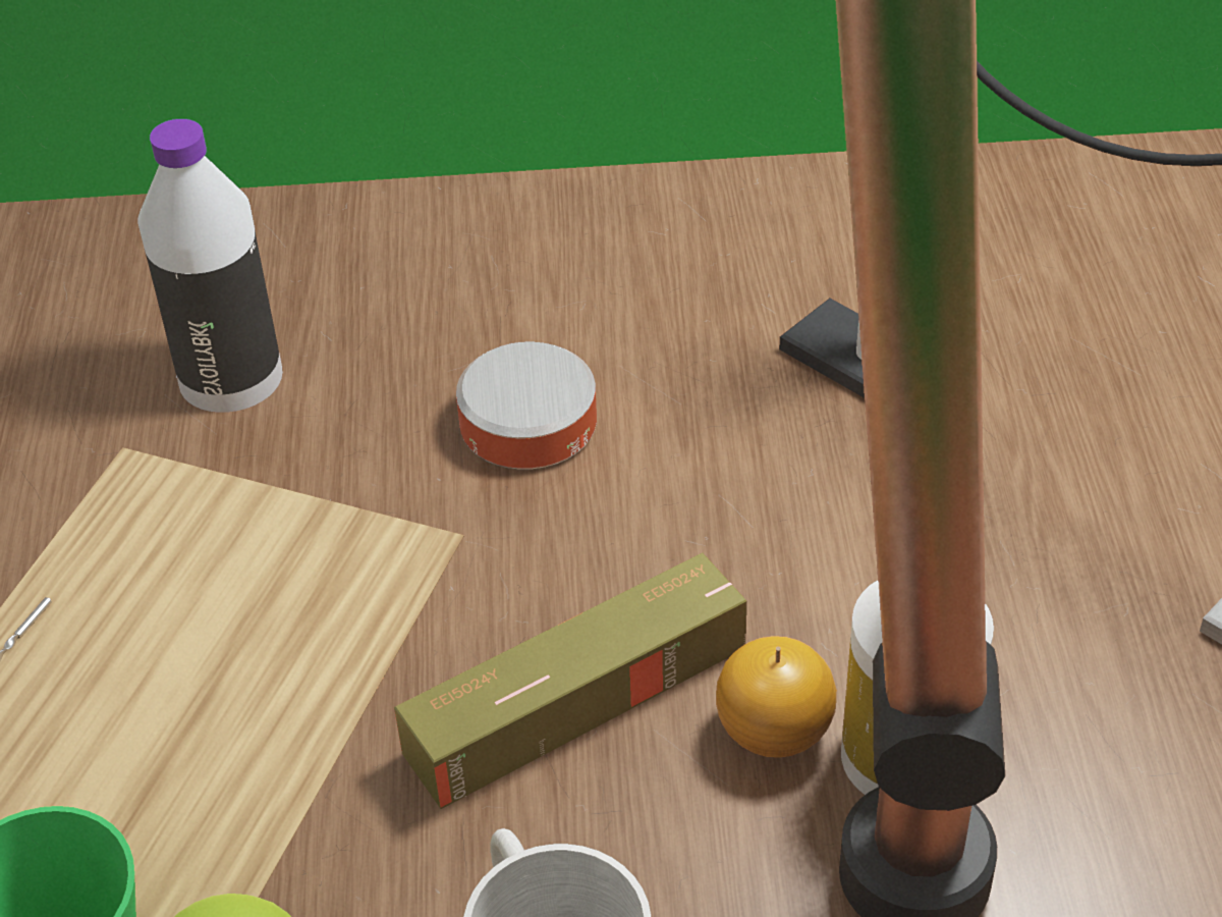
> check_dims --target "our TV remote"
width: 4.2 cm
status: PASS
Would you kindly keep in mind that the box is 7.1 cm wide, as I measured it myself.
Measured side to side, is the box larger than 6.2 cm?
yep
